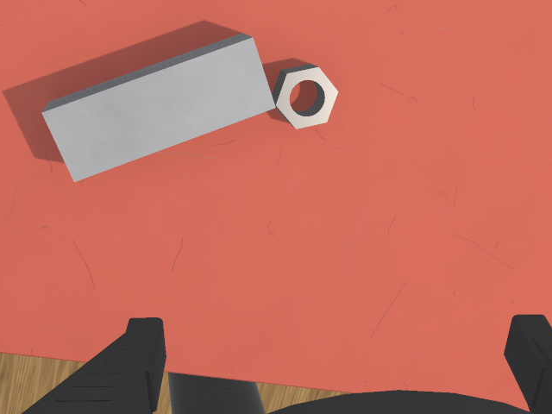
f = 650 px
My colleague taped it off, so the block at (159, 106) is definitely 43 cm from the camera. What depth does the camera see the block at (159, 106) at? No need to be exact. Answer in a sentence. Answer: The depth is 43 cm.
